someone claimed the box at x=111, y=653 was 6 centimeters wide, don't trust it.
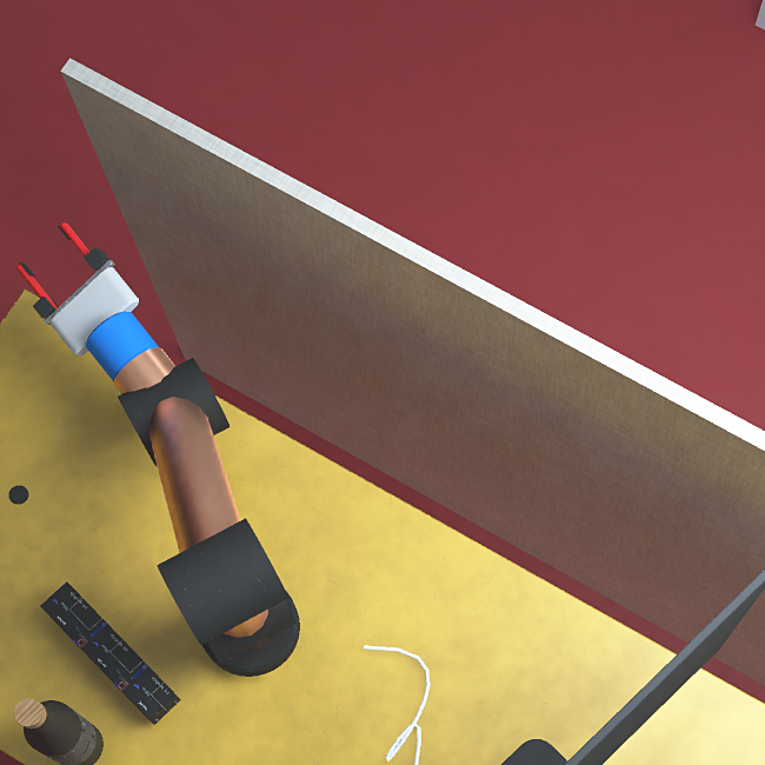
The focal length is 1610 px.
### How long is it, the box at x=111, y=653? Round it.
20 centimeters

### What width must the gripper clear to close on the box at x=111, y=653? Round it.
4 centimeters

